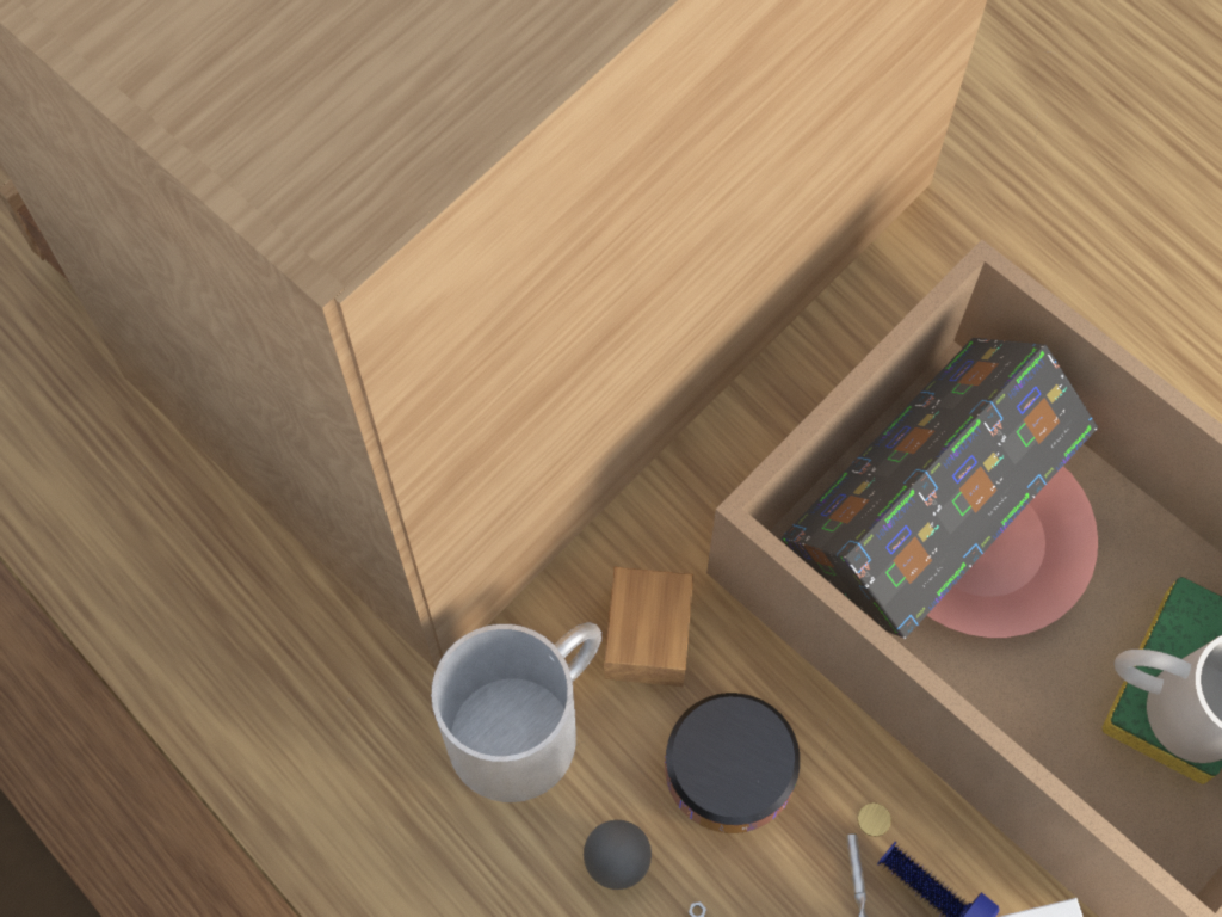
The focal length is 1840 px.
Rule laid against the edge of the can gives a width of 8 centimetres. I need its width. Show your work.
Actual size ≈ 8.0 cm (as stated)
No estimate is needed, so the answer is 8.0 cm.
